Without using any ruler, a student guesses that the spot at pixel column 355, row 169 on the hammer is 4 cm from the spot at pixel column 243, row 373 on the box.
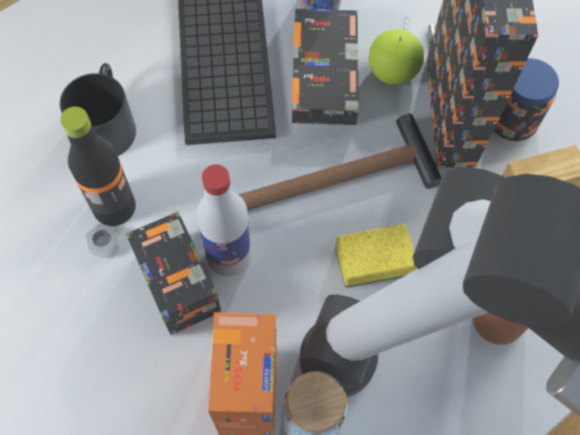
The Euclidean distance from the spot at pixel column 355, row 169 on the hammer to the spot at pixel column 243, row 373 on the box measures 37 cm.
